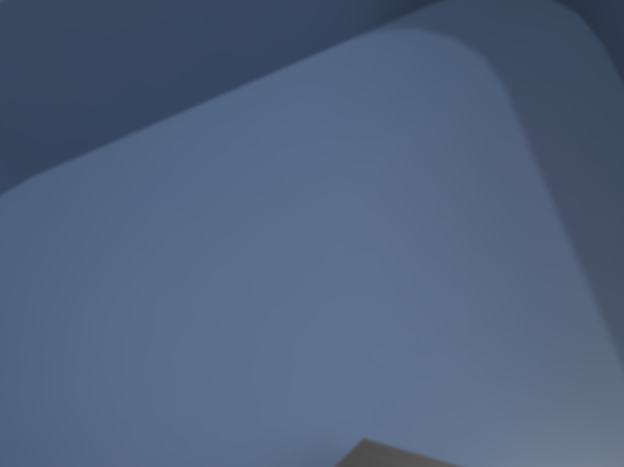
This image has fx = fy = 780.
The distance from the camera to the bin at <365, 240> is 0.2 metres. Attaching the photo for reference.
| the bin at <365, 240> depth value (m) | 0.2 |
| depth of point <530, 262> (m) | 0.179 |
